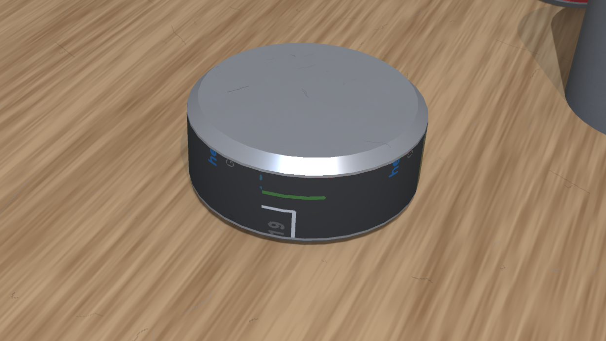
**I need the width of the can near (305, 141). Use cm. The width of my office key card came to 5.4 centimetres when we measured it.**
About 8.1 centimetres

